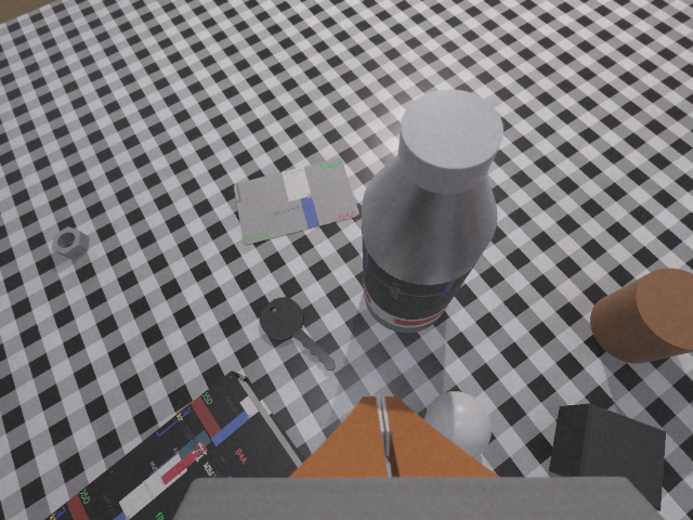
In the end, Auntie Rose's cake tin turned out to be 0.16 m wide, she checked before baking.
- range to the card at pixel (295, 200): 0.29 m
